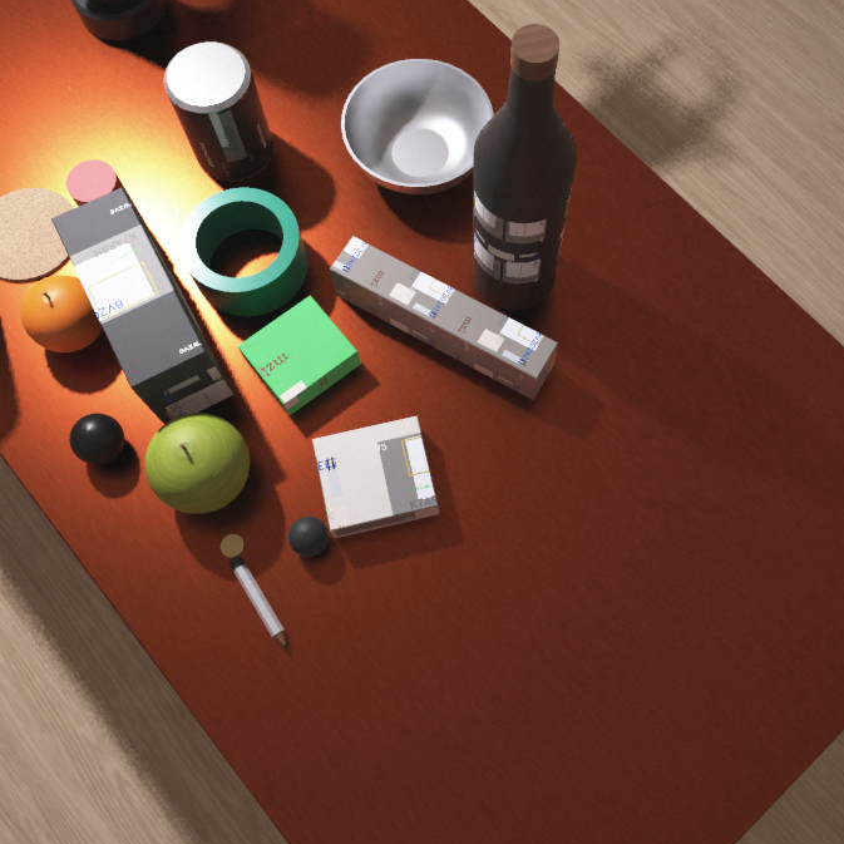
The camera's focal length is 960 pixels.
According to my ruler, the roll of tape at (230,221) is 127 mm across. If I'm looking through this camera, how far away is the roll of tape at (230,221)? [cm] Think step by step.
True span ≈ 12.7 cm (given)
Edge pixels: (189, 270), (300, 233)
Span in pixels = √((300 − 189)² + (270 − 233)²) = 117 px
Distance from the camera = focal length × true span / span in pixels = 960 × 12.7 / 117 = 104.2 cm
